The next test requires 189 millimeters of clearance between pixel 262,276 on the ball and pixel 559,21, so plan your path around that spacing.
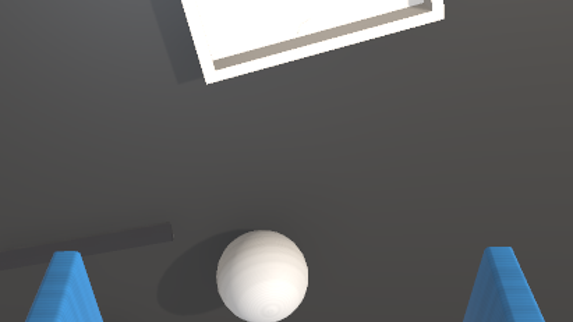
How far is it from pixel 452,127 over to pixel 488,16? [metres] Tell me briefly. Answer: I get 0.055 m.
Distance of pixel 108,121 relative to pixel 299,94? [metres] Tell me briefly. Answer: Approximately 0.08 m.
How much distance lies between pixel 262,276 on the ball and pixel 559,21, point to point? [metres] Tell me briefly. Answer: Straight line: 0.169 m.
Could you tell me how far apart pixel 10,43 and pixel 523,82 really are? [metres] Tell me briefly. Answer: I'd say 0.219 m.
